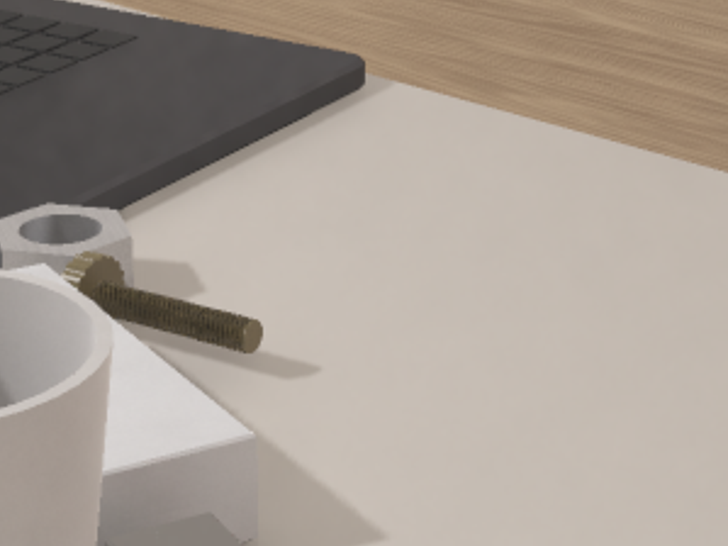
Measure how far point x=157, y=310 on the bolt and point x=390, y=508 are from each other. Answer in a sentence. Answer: Measured point to point, point x=157, y=310 on the bolt and point x=390, y=508 are 4 inches apart.
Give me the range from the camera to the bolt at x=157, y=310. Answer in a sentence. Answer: The z-distance from the camera to the bolt at x=157, y=310 is 25 inches.
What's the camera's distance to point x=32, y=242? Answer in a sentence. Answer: Point x=32, y=242 has a depth from the camera of 26 inches.
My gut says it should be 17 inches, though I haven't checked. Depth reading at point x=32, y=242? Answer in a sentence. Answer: Measured from the camera, point x=32, y=242 is 26 inches away.
